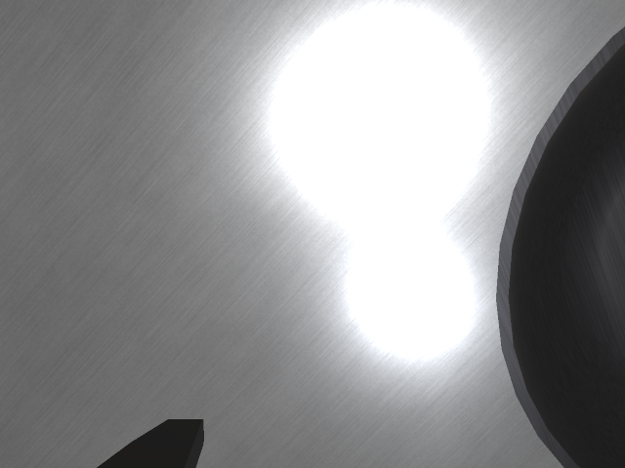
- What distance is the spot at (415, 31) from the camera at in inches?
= 5.9
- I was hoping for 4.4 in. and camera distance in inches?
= 5.9
